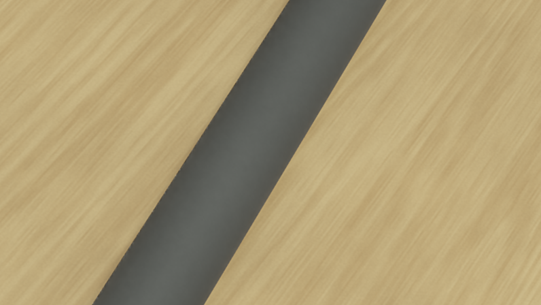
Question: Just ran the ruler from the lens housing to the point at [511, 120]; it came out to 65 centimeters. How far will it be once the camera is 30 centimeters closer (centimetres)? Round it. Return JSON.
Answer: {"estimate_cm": 35}

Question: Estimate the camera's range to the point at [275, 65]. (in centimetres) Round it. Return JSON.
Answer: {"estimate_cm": 61}

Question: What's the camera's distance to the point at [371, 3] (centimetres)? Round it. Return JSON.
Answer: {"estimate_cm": 64}

